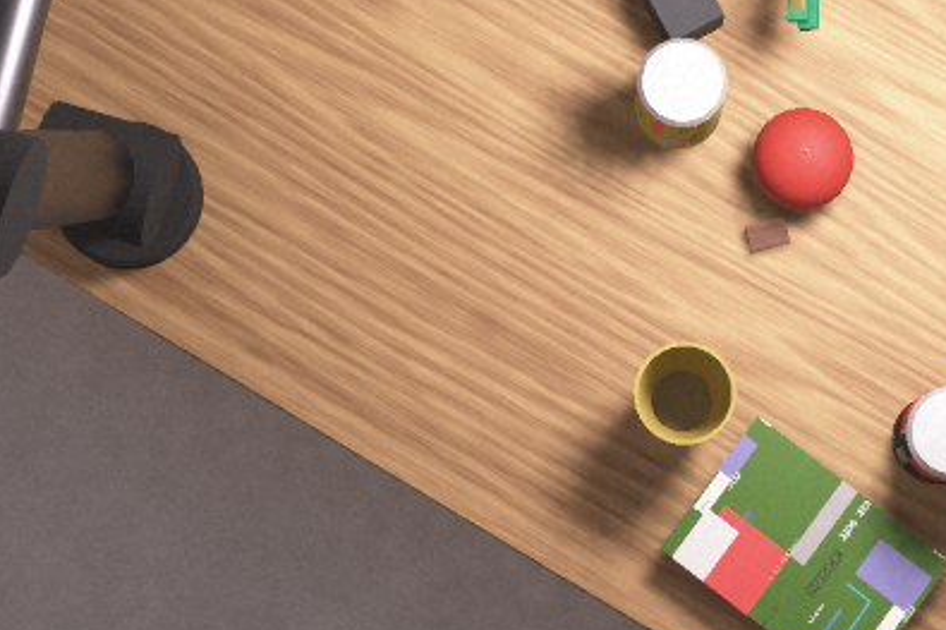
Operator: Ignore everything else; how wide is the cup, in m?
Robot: 0.08 metres
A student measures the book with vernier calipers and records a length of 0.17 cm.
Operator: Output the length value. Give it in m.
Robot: I think there's been a mix-up: it looks like 0.17 metres, not 0.17 cm.
